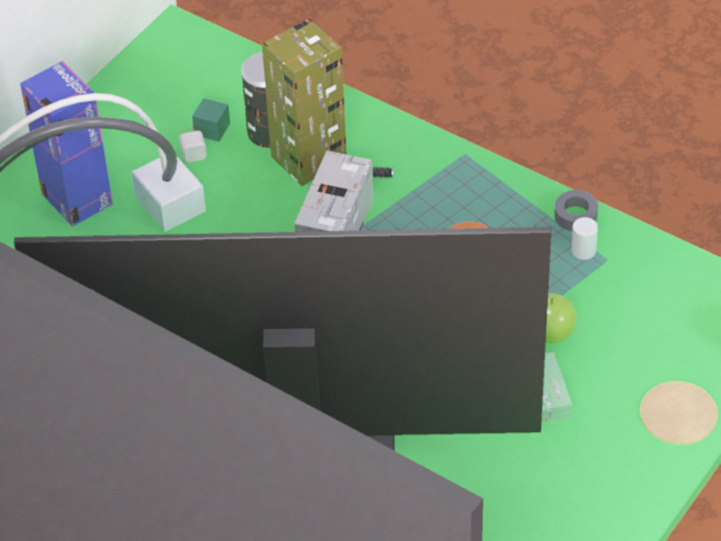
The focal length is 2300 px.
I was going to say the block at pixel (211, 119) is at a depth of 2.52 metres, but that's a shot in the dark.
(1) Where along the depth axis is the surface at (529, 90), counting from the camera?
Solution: 4.44 metres
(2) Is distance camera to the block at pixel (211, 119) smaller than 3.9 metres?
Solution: Yes
